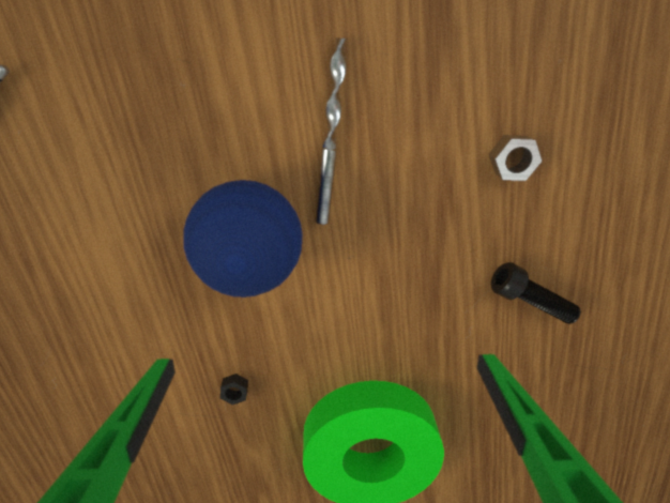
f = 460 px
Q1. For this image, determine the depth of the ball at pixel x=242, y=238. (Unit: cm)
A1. 15.1 cm

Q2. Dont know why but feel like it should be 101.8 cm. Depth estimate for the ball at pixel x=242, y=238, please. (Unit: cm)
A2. 15.1 cm

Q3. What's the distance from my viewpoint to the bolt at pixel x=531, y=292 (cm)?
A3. 20.1 cm

